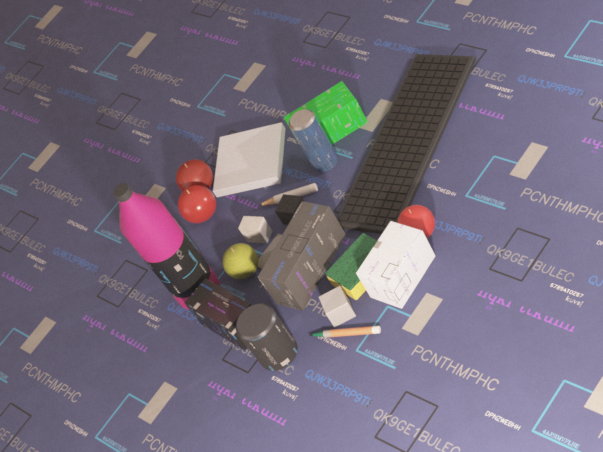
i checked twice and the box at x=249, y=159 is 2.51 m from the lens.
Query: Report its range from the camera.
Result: 2.51 m.
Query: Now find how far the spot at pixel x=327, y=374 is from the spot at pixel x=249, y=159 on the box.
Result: 0.56 m.
